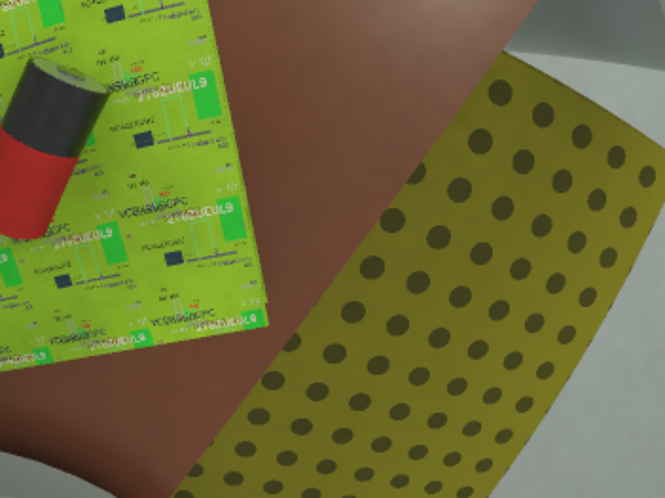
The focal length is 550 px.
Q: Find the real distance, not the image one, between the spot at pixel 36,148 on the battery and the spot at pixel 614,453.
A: Around 1.61 metres.
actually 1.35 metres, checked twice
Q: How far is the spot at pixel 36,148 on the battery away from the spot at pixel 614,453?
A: 1.35 metres.
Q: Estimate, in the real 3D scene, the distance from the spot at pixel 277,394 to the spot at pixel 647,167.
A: Around 0.2 metres.
